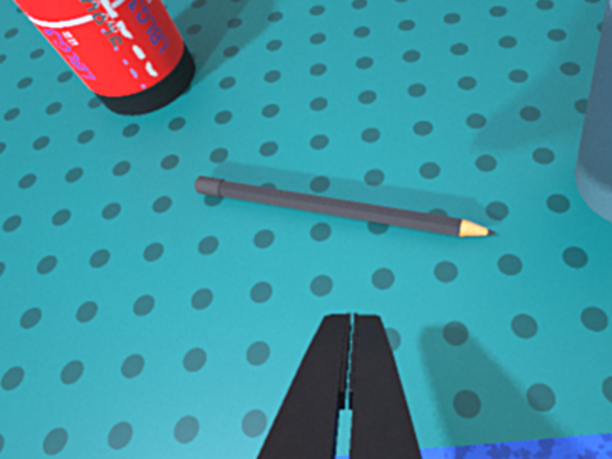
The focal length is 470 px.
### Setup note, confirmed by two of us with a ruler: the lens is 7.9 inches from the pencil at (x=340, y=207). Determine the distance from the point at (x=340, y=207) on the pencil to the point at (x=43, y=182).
6.3 inches

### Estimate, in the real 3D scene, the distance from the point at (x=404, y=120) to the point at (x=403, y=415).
6.6 inches

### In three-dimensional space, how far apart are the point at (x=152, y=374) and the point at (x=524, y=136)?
7.4 inches

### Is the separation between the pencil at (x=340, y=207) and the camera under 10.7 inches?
Yes

